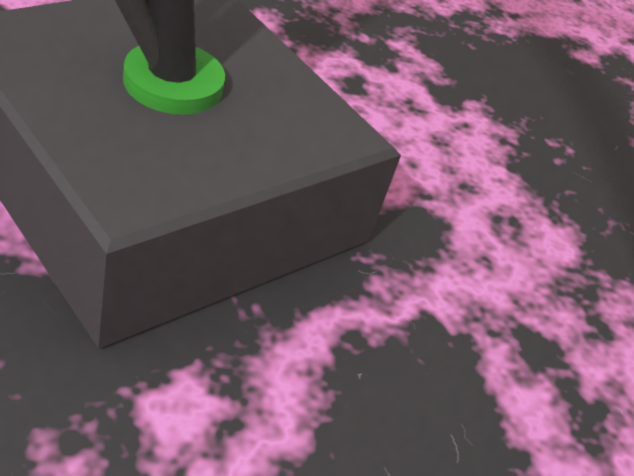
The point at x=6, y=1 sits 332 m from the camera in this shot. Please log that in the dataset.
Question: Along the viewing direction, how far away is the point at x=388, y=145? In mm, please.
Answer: 254 mm

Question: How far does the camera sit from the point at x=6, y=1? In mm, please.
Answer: About 332 mm, going by the photo. Is 332 m a typo?

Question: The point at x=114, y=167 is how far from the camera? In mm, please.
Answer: 220 mm

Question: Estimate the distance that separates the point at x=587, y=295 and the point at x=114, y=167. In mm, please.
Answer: 161 mm

